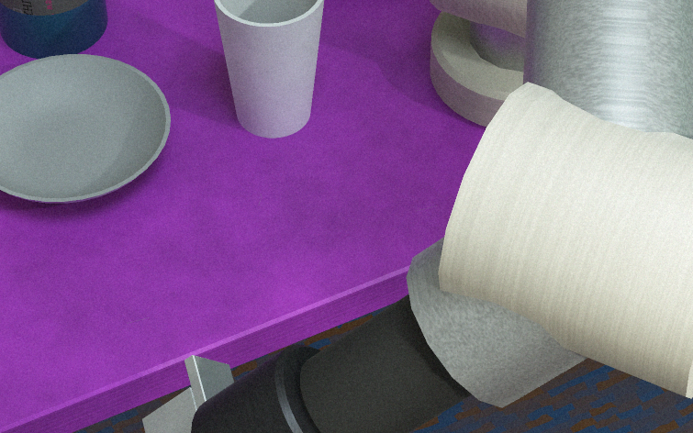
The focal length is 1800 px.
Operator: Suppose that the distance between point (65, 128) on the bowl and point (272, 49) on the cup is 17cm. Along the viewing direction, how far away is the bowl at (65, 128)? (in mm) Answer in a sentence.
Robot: That's 1242 millimeters.
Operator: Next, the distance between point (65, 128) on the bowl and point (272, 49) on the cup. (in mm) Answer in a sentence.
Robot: No need to estimate: it's 170 millimeters.
